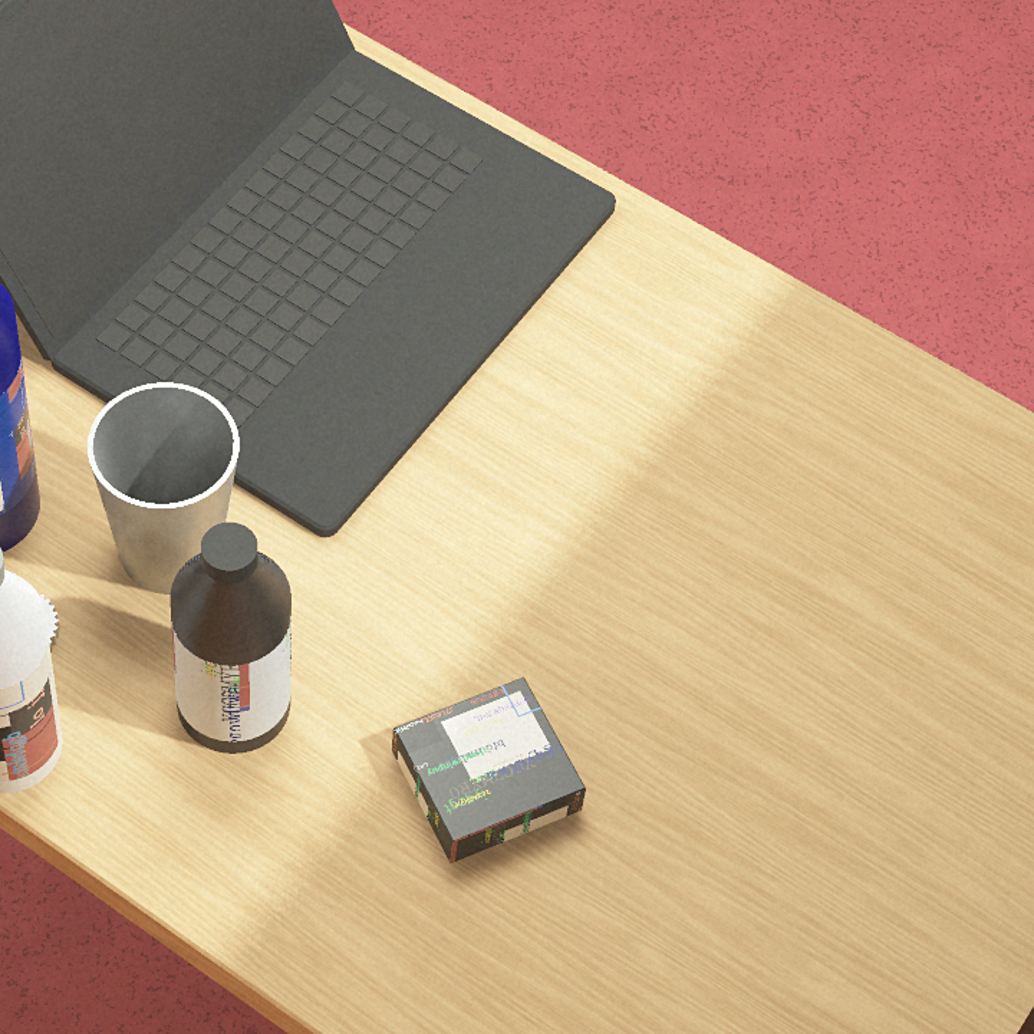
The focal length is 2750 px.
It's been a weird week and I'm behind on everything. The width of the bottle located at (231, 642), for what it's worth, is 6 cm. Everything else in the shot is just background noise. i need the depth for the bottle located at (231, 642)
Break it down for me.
Actual span: about 6.0 cm (given)
Edge pixels: (173, 637), (290, 637)
Apparent span = 290 - 173 = 117 px
Distance = focal length * actual span / apparent span = 2750 * 6.0 / 117 = 141.0 cm
